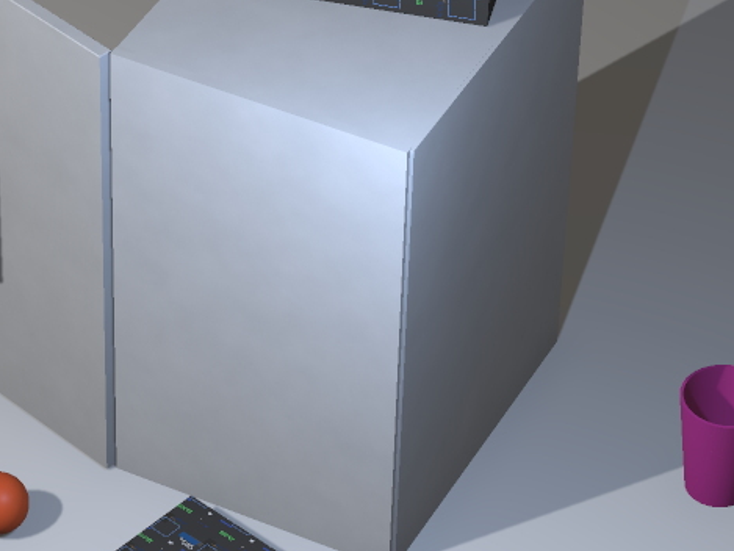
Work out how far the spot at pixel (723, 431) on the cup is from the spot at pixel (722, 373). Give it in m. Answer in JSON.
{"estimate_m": 0.08}
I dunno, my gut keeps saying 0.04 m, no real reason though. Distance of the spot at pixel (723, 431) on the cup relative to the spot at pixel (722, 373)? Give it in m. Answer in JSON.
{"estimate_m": 0.08}
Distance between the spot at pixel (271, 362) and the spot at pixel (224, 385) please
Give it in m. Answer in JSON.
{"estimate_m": 0.07}
